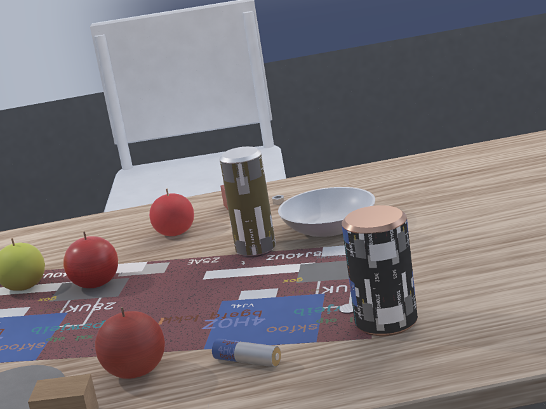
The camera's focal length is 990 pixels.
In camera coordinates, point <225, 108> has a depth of 101 inches.
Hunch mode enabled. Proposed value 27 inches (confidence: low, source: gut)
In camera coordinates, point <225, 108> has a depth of 101 inches.
